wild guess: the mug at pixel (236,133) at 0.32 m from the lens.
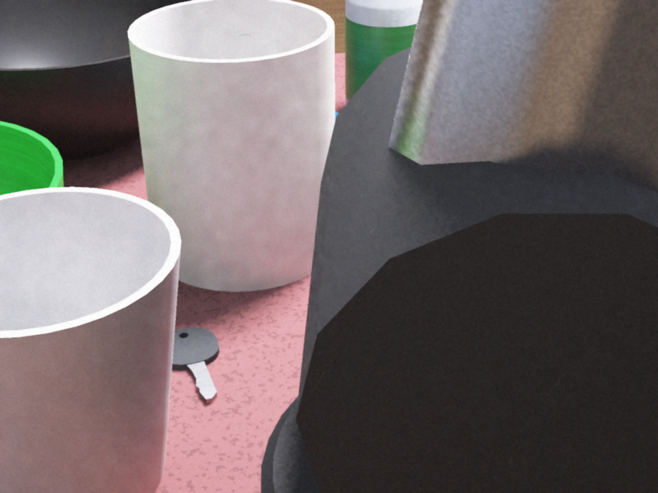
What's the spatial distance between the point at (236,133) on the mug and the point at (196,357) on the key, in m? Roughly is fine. 0.1
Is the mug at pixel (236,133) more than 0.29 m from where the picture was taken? yes
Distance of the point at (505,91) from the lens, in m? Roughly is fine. 0.21
